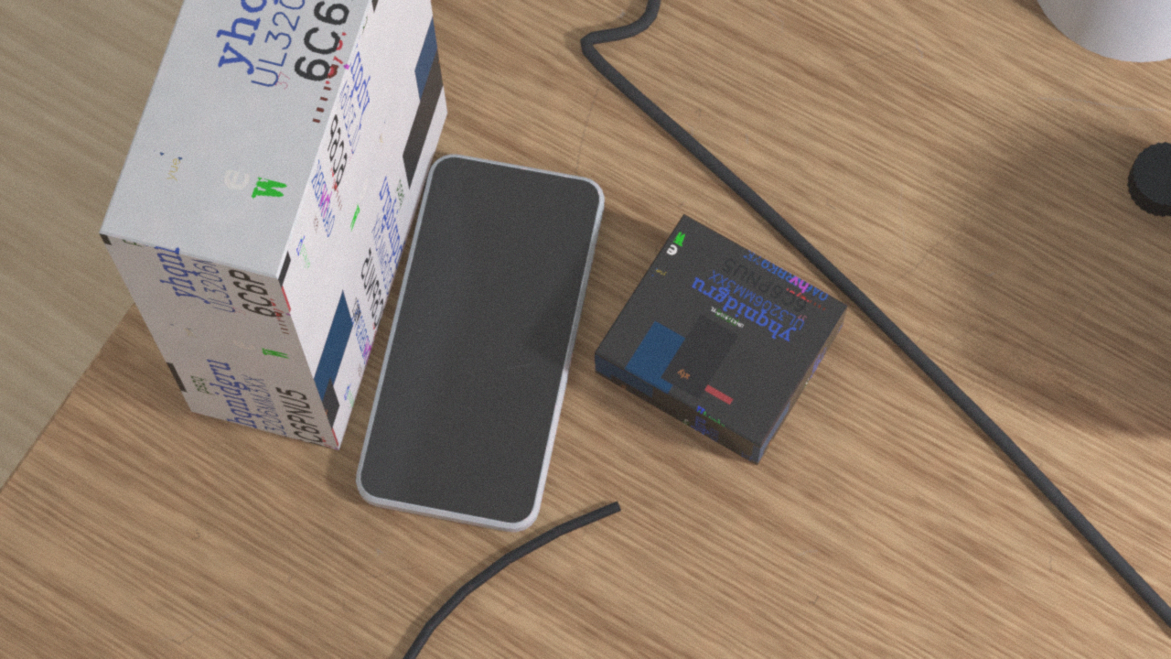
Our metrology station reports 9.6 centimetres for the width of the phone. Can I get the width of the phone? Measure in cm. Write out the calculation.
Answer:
Real size = 9.6 cm (as stated)
No estimate is needed, so the answer is 9.6 cm.
